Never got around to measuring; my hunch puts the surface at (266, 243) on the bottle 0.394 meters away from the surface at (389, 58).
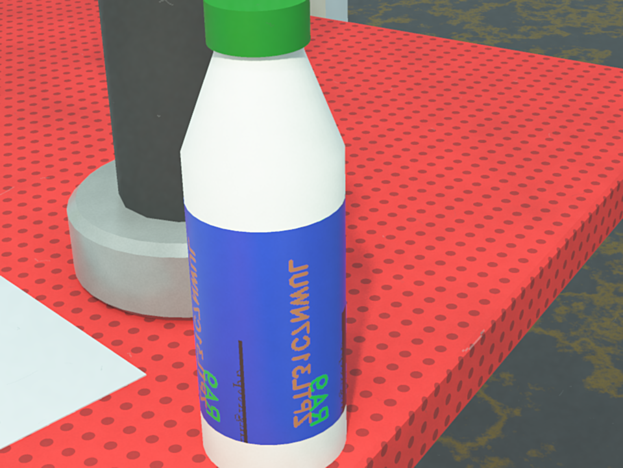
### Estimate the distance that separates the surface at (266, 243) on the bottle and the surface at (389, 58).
0.423 meters

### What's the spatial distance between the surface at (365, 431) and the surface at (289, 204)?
0.105 meters

